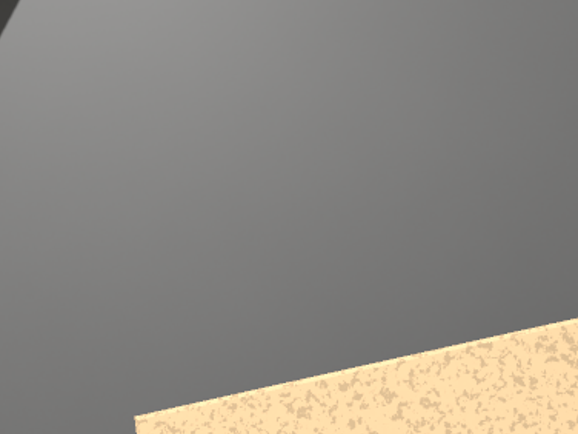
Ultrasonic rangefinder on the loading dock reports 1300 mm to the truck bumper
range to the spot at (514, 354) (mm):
168
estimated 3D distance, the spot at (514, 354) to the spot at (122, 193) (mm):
83
